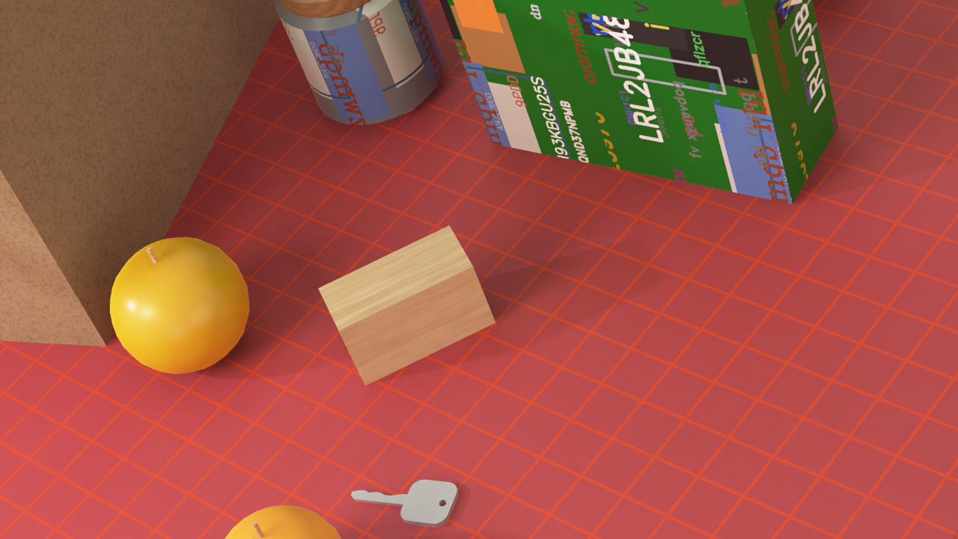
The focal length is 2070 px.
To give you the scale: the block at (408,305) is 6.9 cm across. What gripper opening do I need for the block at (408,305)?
6.9 cm

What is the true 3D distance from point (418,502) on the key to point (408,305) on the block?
9.7 cm

